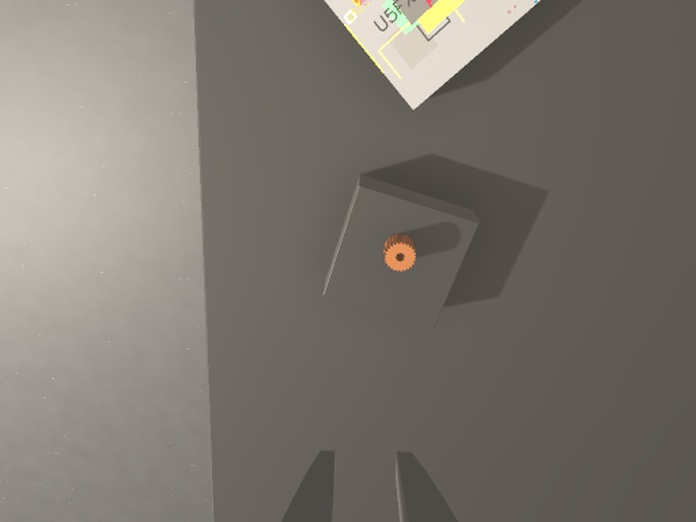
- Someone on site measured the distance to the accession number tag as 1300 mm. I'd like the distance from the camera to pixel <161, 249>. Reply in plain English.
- Pixel <161, 249> is at a depth of 1446 mm.
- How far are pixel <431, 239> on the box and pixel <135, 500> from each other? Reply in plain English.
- Between pixel <431, 239> on the box and pixel <135, 500>, the distance is 1811 mm.
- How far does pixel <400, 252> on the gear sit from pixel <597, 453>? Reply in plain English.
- Taking depth into account, pixel <400, 252> on the gear and pixel <597, 453> are 310 mm apart.
